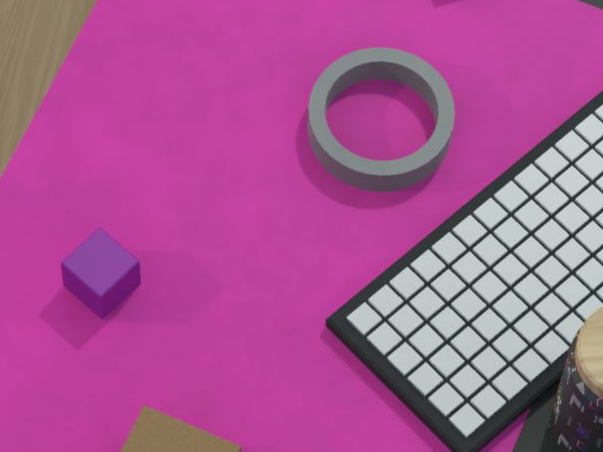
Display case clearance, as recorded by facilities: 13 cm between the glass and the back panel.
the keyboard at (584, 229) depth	178 cm
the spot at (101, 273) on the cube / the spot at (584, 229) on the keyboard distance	32 cm
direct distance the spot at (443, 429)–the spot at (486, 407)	3 cm
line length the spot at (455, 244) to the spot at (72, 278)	25 cm
